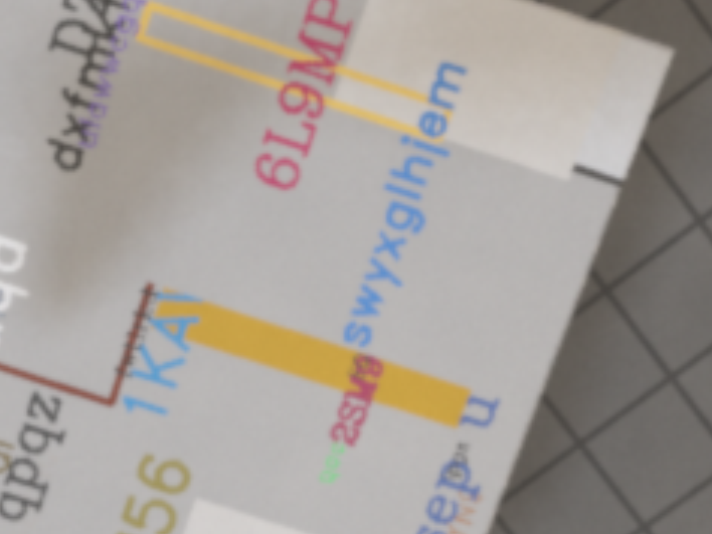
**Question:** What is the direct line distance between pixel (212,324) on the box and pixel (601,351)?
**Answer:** 13.1 centimetres

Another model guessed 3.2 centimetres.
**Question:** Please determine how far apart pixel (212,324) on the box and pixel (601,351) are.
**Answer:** 13.1 centimetres

